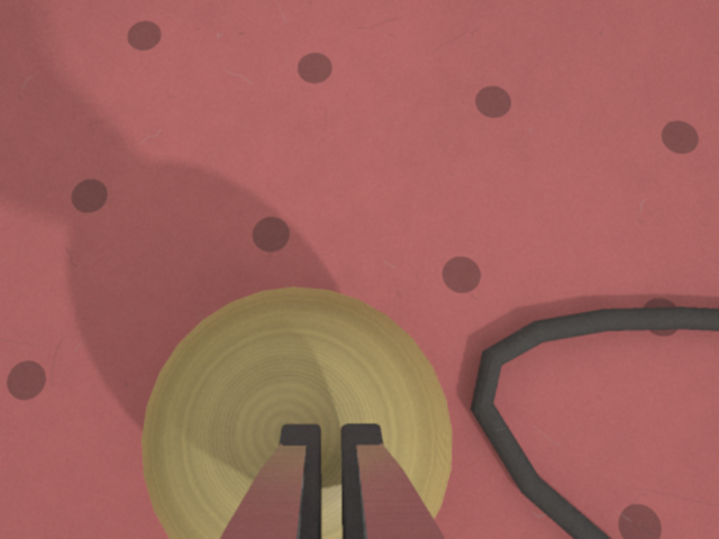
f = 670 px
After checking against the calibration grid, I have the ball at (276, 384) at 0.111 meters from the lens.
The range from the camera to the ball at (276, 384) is 0.111 meters.
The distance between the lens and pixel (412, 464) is 0.116 meters.
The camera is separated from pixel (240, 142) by 0.189 meters.
